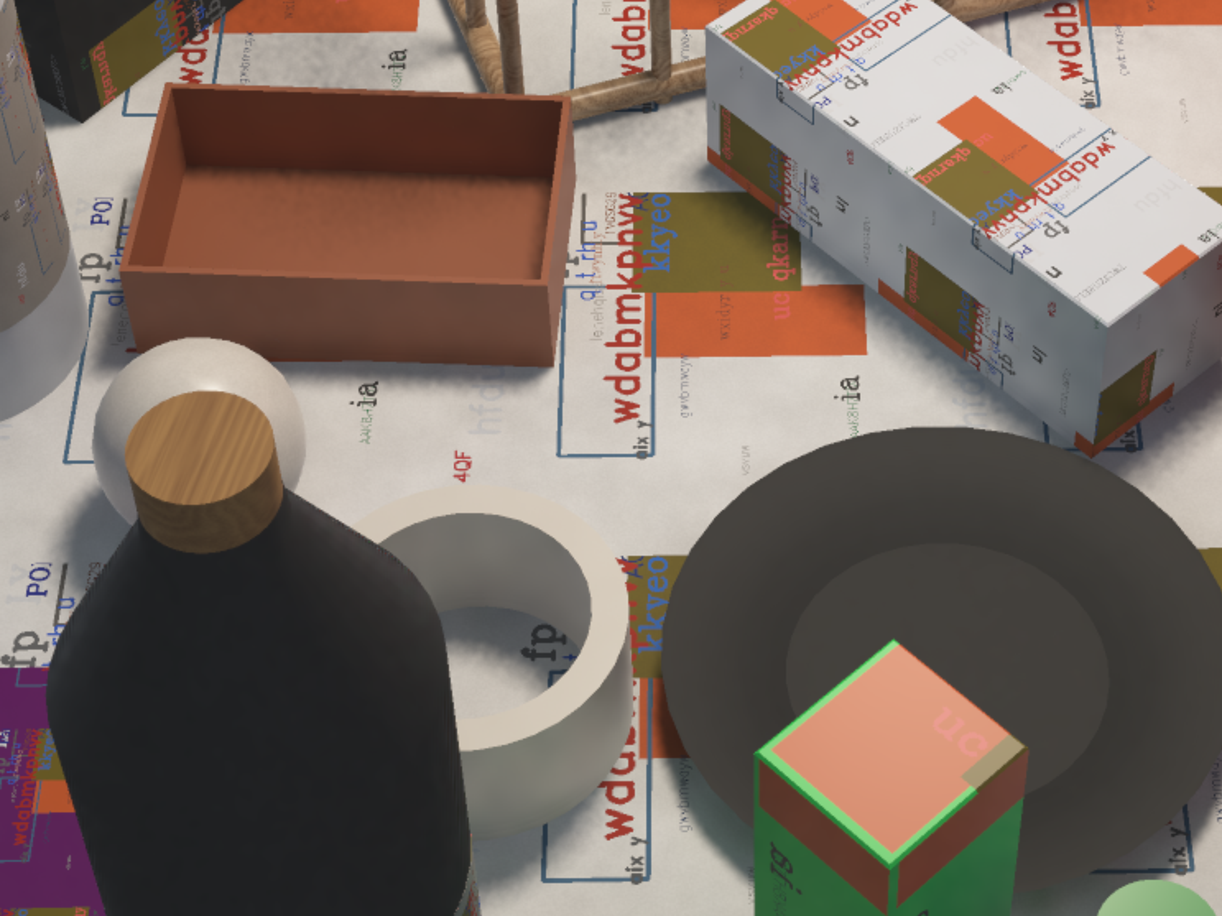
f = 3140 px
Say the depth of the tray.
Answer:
~1.101m
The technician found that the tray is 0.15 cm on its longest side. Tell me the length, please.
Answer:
That 0.15 cm doesn't fit this picture. I'd estimate 0.146m.
